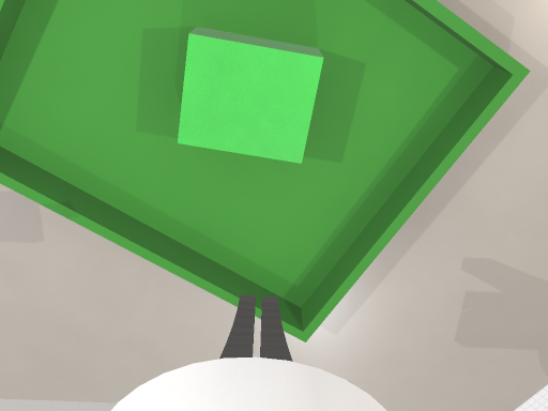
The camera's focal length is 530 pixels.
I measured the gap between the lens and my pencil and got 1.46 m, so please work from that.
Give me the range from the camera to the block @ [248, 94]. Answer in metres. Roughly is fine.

~0.23 m

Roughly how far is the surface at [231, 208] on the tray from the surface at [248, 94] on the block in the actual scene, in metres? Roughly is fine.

~0.07 m

